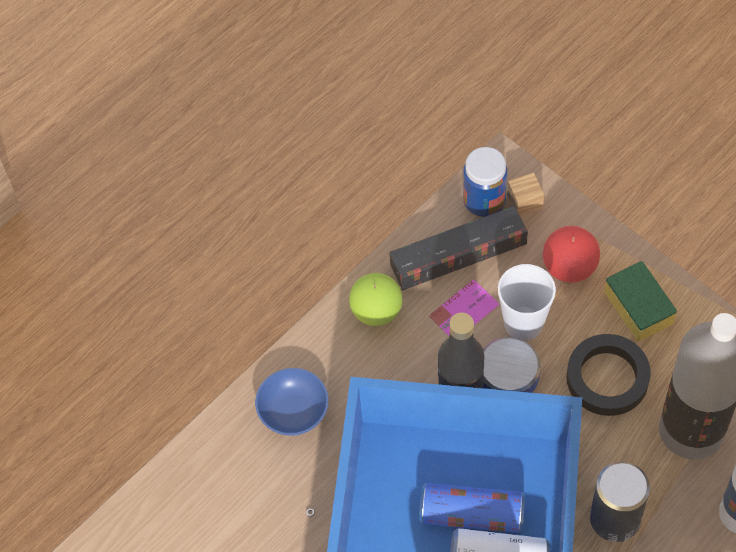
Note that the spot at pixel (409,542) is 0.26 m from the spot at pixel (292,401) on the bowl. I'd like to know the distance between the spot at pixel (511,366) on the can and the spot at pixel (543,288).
Around 0.12 m.
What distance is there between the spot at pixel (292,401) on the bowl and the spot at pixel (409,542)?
0.26 m.
